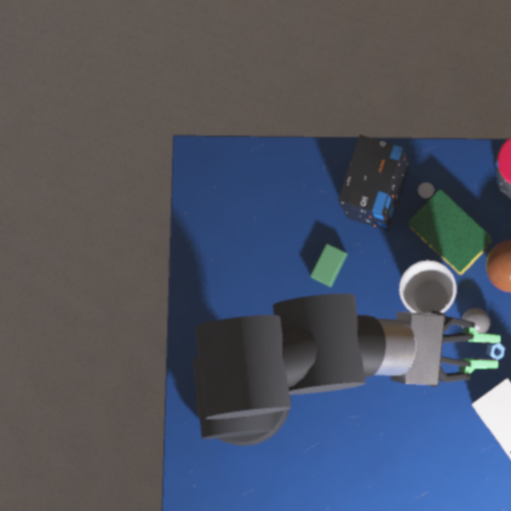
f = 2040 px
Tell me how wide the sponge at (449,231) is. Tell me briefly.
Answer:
Close to 7 cm.
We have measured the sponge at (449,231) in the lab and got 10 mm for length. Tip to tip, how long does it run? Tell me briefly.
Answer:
That 10 mm doesn't fit this picture. I'd estimate 10 cm.
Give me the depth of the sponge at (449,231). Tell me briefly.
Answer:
Approximately 284 cm.
